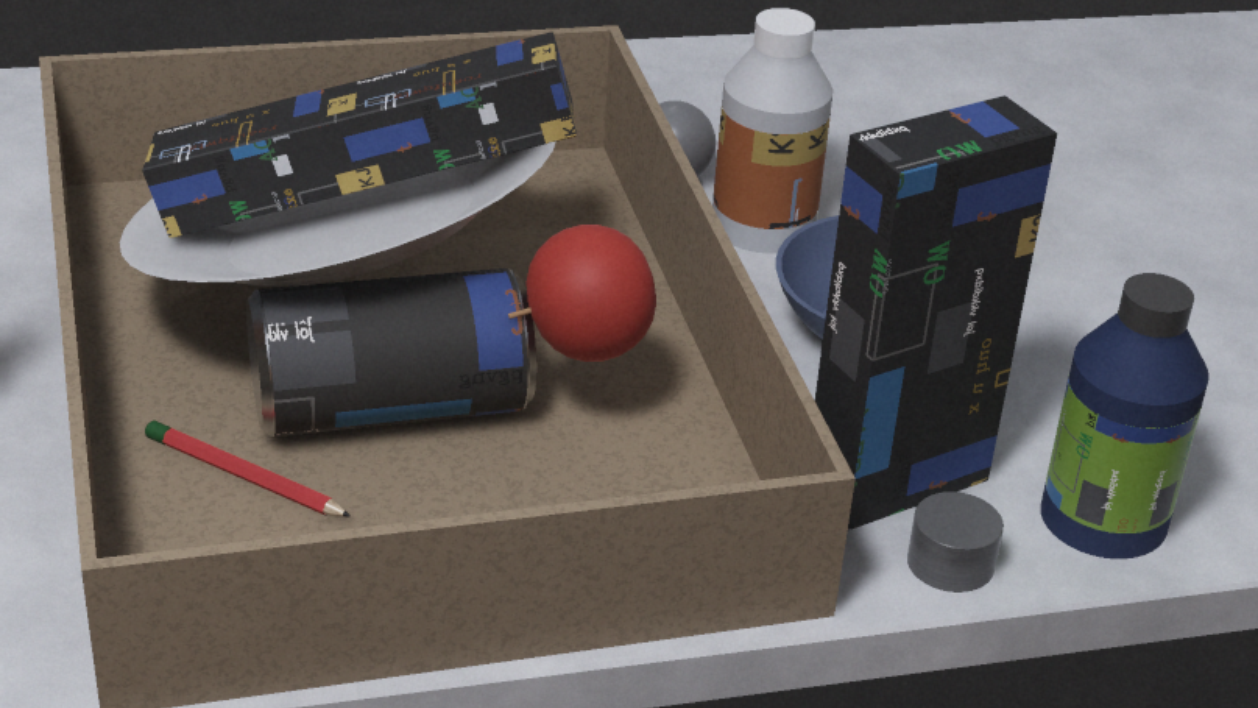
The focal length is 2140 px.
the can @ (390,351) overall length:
4.9 inches.
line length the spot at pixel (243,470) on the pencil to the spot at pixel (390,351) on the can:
3.2 inches.
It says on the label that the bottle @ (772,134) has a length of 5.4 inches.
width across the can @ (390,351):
2.7 inches.
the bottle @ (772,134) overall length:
5.4 inches.
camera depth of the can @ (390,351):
40 inches.
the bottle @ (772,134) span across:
2.3 inches.
